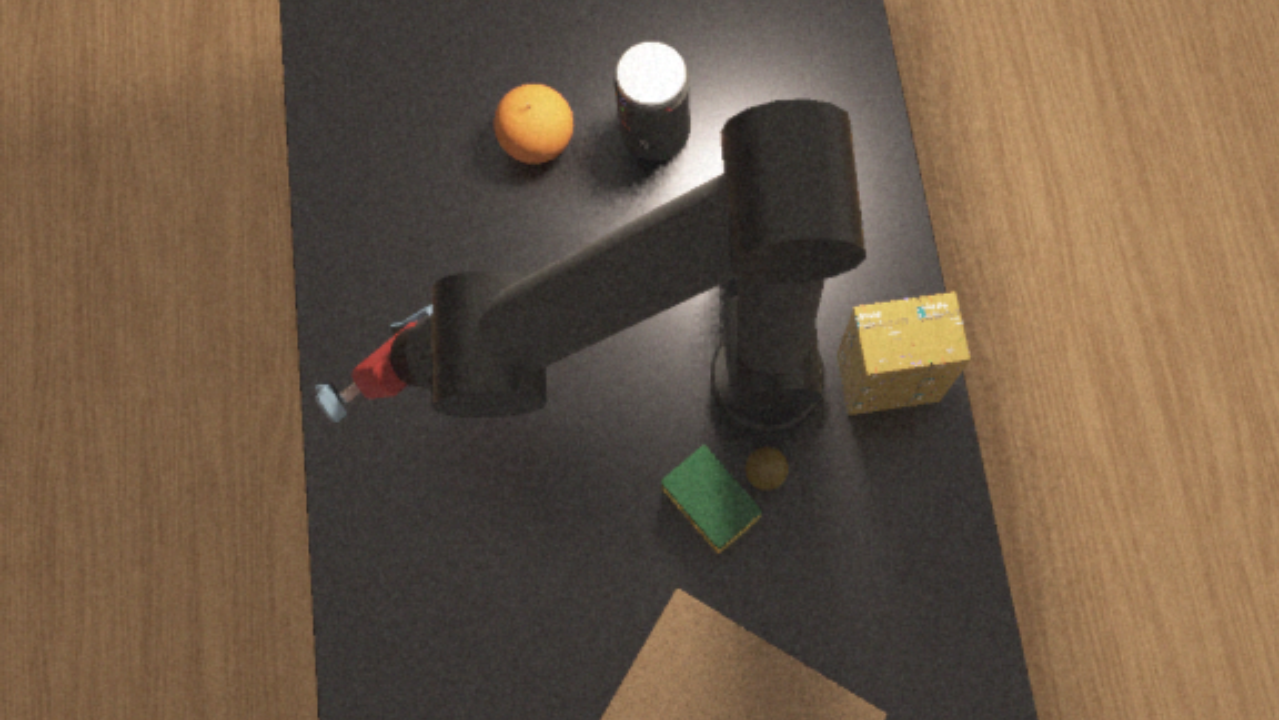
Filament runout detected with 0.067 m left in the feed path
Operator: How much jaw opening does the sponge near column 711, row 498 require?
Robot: 0.06 m, roughly.
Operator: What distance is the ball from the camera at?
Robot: I'd estimate 1.28 m.
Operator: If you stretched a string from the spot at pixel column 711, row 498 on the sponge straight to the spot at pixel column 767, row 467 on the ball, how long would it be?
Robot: approx 0.06 m
